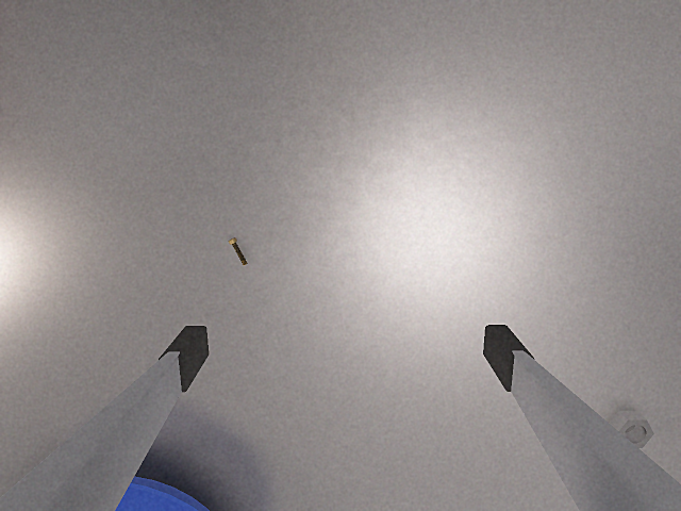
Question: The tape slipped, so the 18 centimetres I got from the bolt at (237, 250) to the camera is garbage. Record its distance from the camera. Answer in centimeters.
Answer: 25.8

